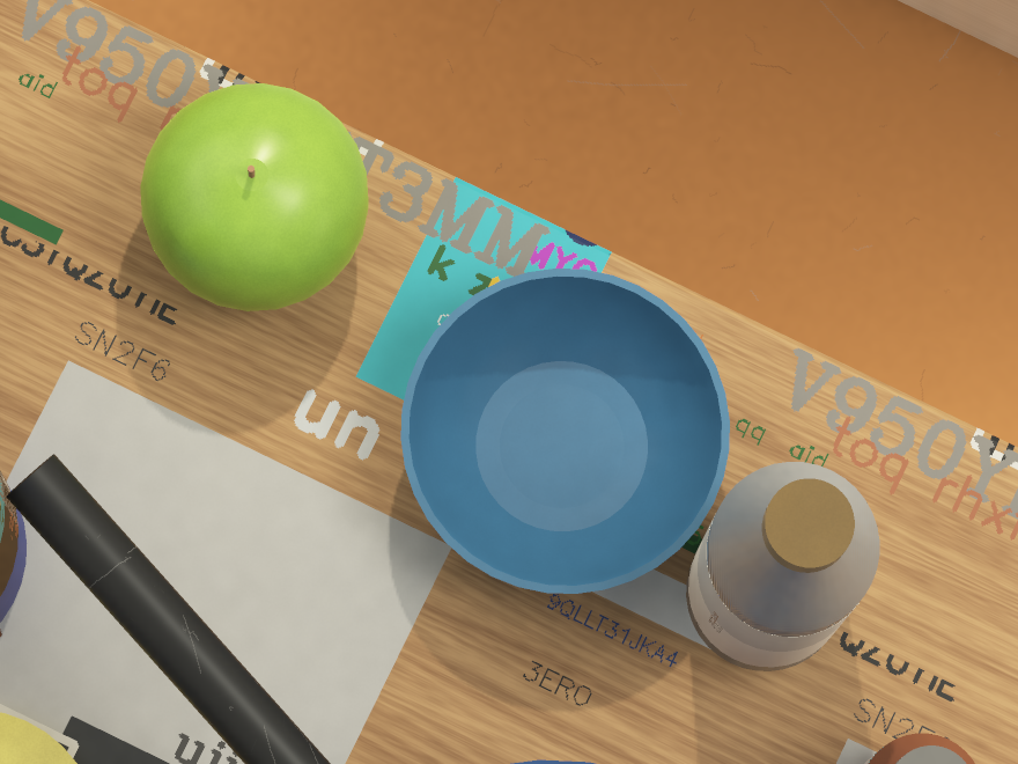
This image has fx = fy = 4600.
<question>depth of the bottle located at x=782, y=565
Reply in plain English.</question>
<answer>Depth: 1.54 meters.</answer>
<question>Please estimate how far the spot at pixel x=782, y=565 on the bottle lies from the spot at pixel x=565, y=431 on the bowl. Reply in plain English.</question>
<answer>Somewhere around 0.2 meters.</answer>
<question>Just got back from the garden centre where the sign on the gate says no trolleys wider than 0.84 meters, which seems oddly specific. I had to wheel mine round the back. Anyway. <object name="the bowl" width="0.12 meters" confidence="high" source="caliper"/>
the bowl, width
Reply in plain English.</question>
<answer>0.12 meters</answer>
